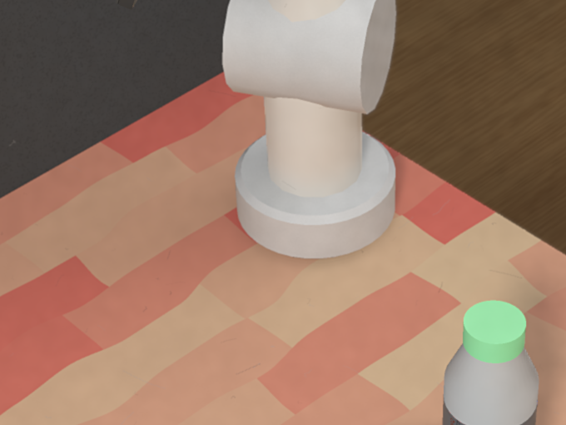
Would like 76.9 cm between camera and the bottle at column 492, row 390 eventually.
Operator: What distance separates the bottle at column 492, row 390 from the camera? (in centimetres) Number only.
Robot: 85.8
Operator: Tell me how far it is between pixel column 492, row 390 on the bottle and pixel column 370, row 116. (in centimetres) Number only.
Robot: 189.7
